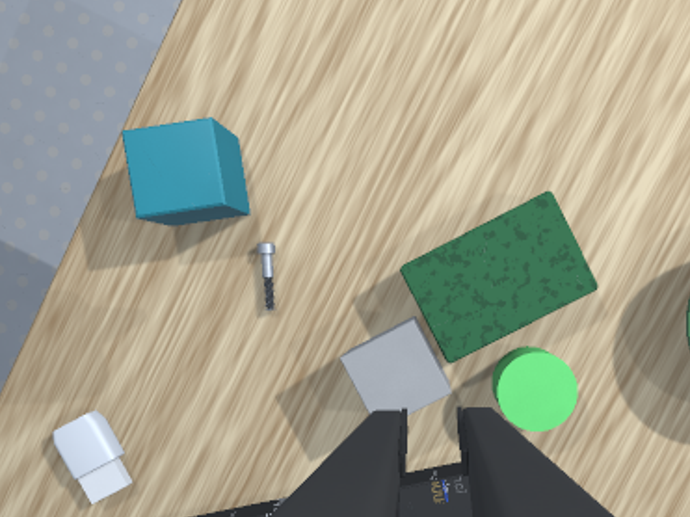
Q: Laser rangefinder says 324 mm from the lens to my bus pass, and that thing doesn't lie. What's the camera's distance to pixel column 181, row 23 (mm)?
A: about 351 mm
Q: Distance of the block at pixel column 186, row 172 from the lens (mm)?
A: about 302 mm
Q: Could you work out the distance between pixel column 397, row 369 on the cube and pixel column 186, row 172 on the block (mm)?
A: about 138 mm
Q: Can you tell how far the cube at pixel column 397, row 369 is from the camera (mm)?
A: about 285 mm
